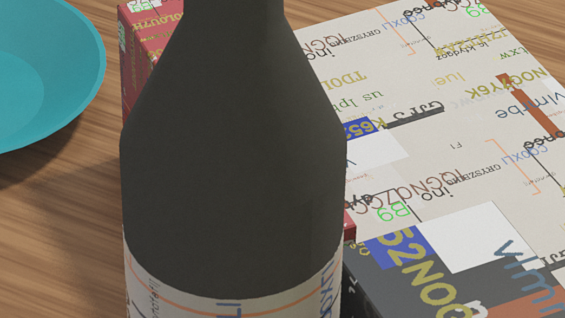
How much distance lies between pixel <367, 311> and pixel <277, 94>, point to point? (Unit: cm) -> 11.1
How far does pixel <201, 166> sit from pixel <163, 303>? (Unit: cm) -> 6.2
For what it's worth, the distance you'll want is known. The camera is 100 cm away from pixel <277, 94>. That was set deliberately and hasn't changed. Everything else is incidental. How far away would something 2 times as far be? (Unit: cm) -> 200
